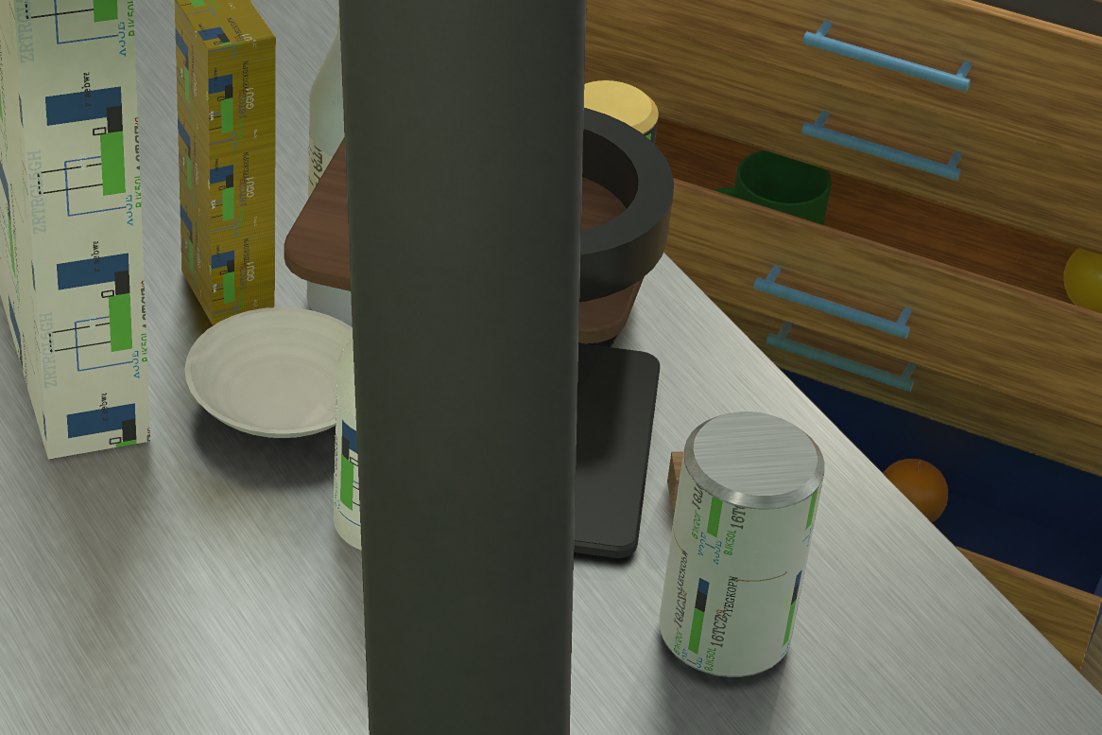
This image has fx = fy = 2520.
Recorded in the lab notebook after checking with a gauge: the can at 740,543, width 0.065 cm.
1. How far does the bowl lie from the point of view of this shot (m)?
Approx. 1.385 m.
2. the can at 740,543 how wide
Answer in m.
That 0.065 cm doesn't fit this picture. I'd estimate 0.065 m.
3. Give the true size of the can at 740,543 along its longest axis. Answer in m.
Approx. 0.132 m.
